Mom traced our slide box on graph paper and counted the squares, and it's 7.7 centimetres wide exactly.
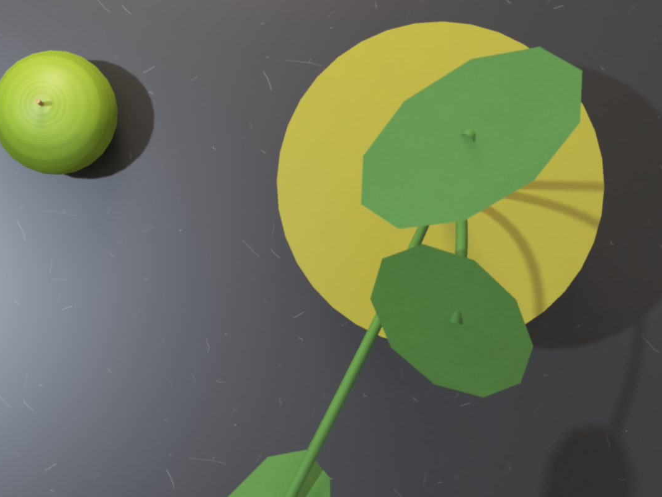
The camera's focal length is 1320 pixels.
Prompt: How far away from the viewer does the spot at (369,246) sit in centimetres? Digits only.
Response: 60

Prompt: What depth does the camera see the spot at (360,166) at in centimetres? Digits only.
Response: 60.1

